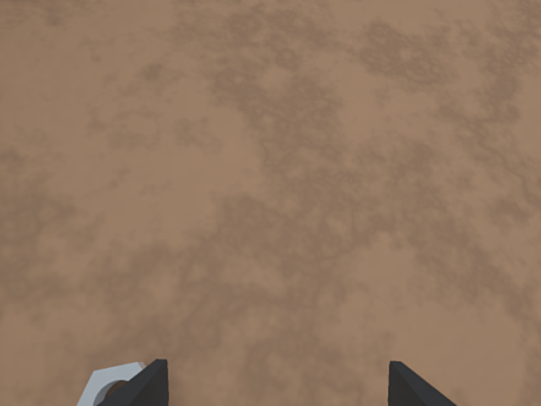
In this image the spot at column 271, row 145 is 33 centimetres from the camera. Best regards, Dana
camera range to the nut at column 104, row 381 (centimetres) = 22
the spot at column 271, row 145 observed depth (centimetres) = 33
